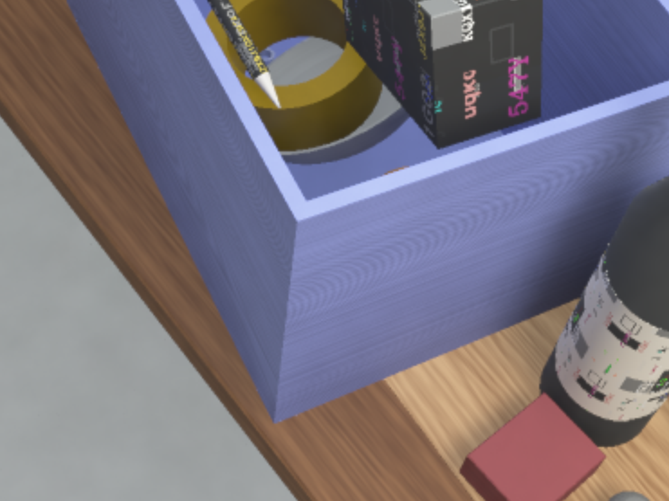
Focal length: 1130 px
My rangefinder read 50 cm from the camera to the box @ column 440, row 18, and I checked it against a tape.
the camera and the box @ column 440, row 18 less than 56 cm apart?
Yes.

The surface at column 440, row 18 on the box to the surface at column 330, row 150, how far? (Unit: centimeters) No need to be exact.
14 cm.

